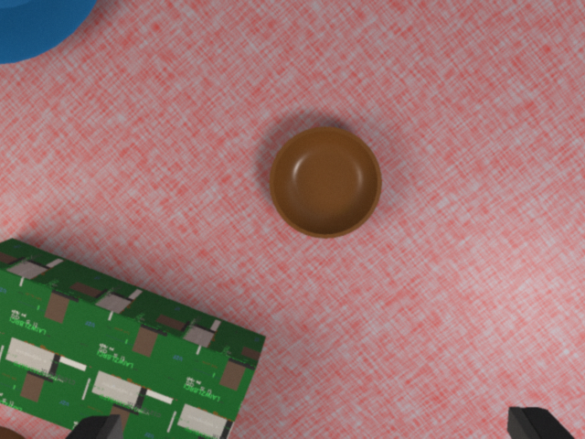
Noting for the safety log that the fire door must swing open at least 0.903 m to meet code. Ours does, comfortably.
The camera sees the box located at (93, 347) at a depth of 0.378 m.
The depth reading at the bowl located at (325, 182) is 0.392 m.
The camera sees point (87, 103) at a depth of 0.398 m.
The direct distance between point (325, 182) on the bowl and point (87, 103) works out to 0.18 m.
